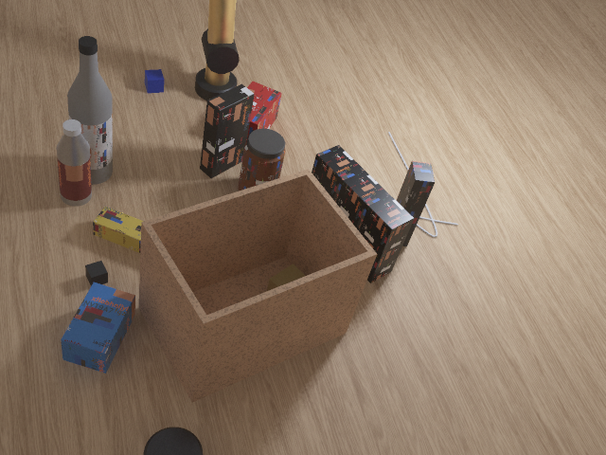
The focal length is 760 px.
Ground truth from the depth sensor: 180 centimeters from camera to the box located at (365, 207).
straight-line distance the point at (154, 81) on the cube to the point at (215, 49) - 21.7 centimeters
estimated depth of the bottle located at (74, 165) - 179.4 centimeters
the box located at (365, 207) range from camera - 180 centimeters
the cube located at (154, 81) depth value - 220.3 centimeters
